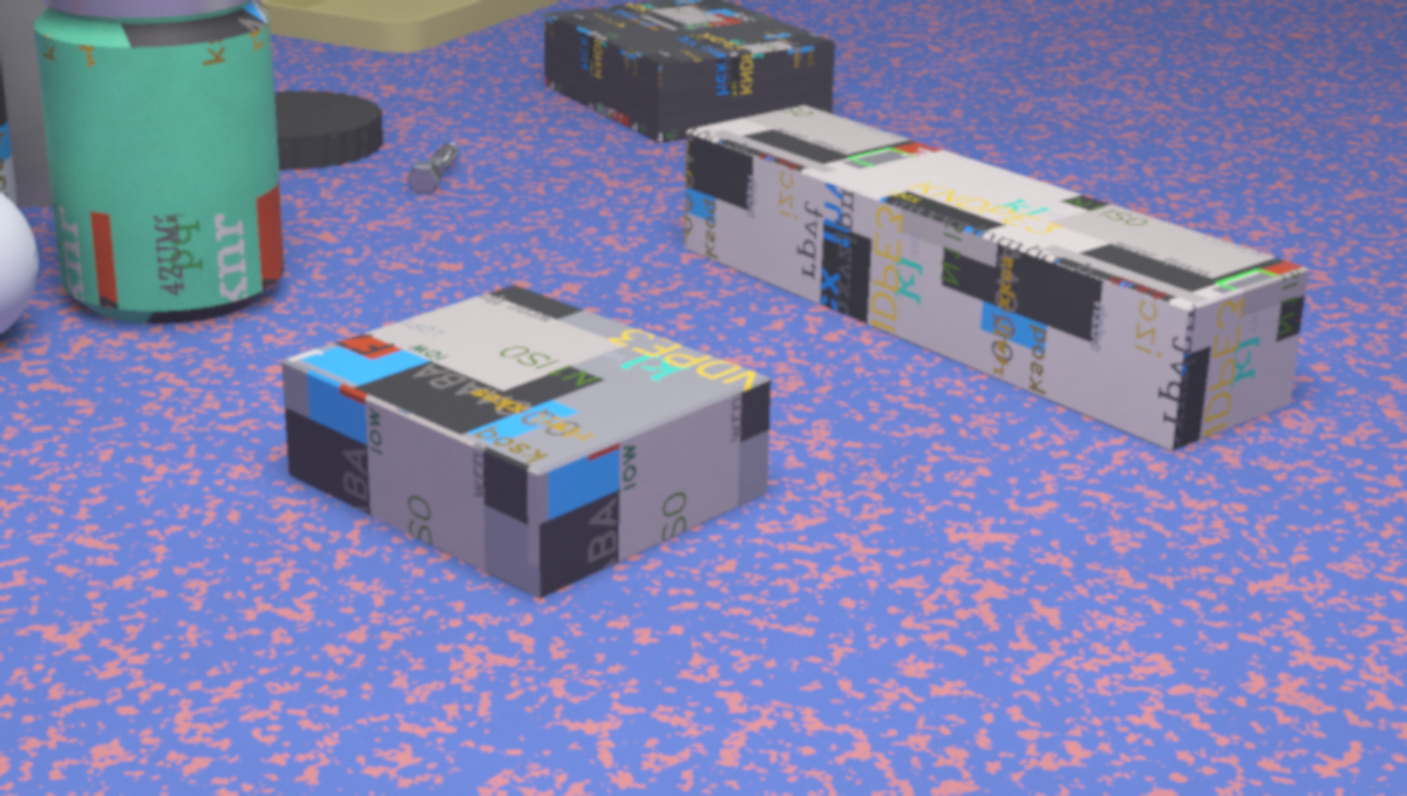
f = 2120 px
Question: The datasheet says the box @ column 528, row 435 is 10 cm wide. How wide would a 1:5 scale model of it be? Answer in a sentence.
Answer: That comes to 2 cm.

